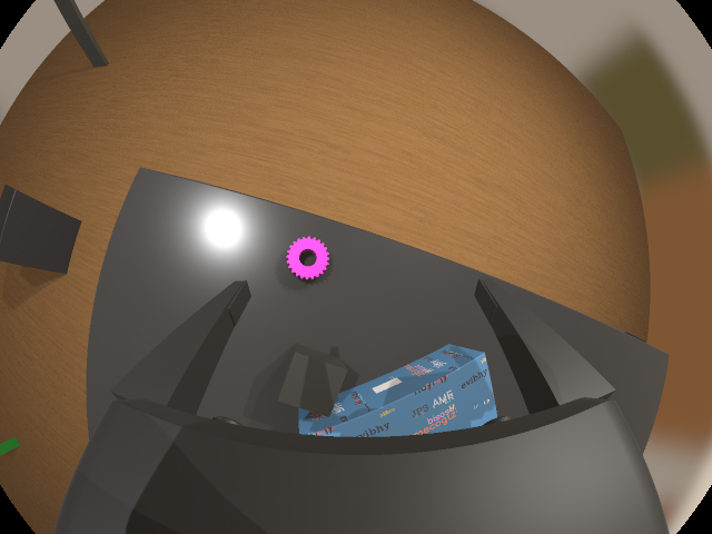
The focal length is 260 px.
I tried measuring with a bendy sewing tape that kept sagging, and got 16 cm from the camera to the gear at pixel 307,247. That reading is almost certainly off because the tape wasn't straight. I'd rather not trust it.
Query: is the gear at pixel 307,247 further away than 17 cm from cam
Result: Yes.
